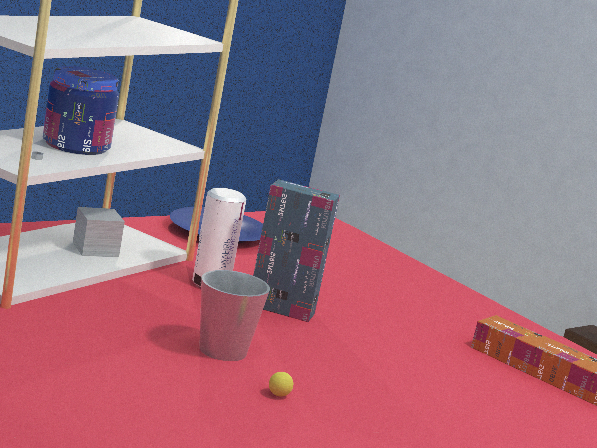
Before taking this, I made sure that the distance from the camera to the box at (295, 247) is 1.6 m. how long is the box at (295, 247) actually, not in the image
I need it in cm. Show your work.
Depth ≈ 160.0 cm (as stated)
Endpoints: (279, 313), (306, 186)
Size in pixels = sqrt((306 - 279)^2 + (313 - 186)^2) = 130 px
Focal length ≈ 1230 px
Real size = depth * size in pixels / focal length = 160.0 * 130 / 1230 = 16.9 cm
